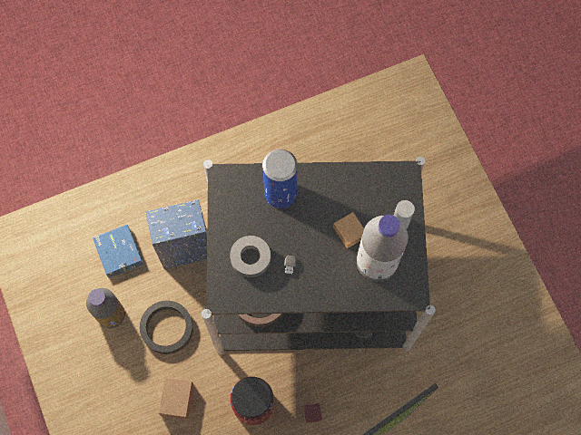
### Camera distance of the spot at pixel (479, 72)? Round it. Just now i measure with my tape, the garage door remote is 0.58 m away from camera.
2.7 m

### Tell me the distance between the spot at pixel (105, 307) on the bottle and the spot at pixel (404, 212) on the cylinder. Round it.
0.6 m

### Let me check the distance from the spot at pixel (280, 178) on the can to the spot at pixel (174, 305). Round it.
0.5 m

